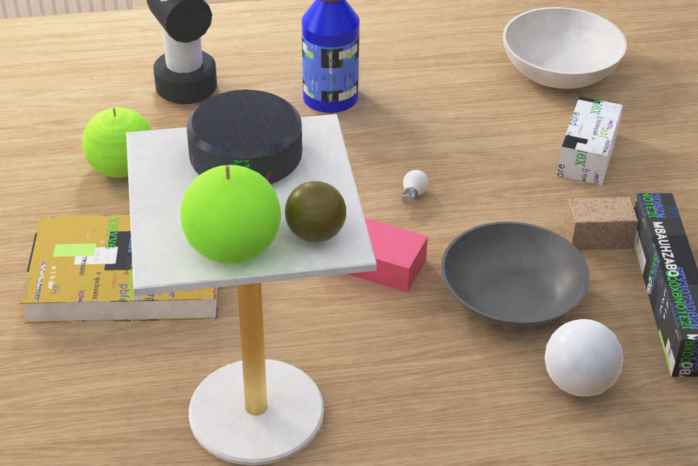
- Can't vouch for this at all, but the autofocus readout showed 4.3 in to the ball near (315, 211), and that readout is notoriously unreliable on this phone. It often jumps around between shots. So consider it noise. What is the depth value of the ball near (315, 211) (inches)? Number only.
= 32.8
